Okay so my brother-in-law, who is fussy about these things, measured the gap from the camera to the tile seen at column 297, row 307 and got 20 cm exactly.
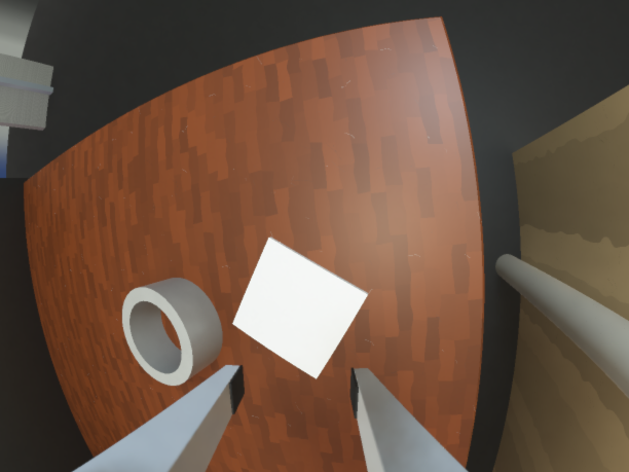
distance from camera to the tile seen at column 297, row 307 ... 20 cm
